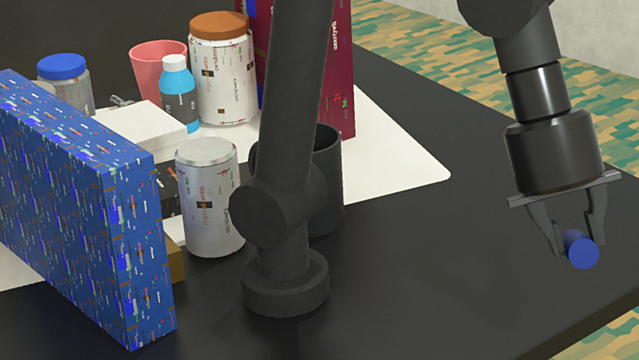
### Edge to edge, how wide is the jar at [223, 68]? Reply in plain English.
Looks like 8 cm.

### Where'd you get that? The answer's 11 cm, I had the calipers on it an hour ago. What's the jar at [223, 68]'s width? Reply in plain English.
11 cm wide.

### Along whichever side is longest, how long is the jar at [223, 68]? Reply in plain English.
20 cm end to end.

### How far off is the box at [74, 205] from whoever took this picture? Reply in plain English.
Depth: 125 cm.

